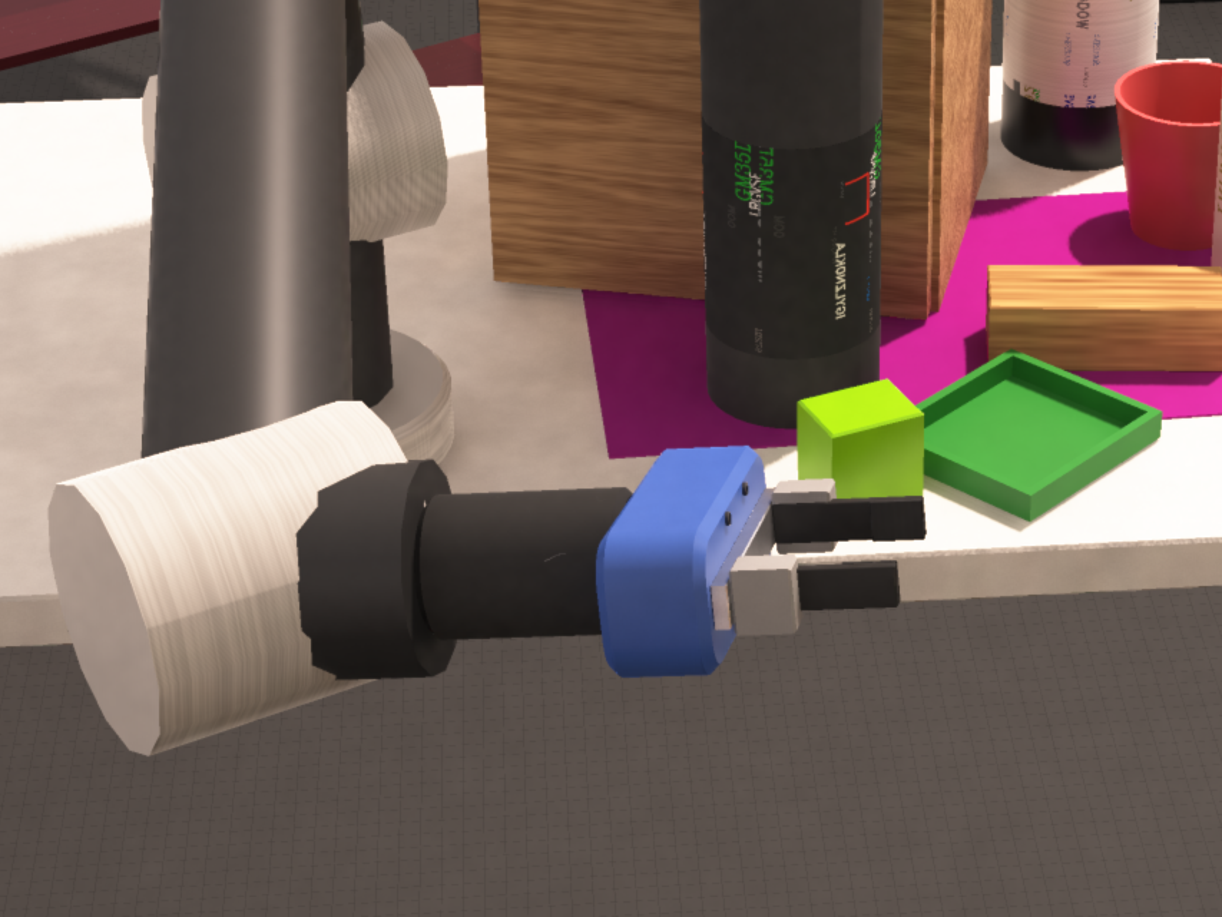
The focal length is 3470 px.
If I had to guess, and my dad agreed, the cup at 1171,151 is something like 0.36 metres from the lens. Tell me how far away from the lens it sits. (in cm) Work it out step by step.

True size ≈ 5.3 cm
Endpoints: (1122, 151), (1216, 157)
Size in pixels = √((1216 - 1122)² + (157 - 151)²) = 94 px
Distance from the camera = focal length · true size / size in pixels = 3470 · 5.3 / 94 = 195.6 cm
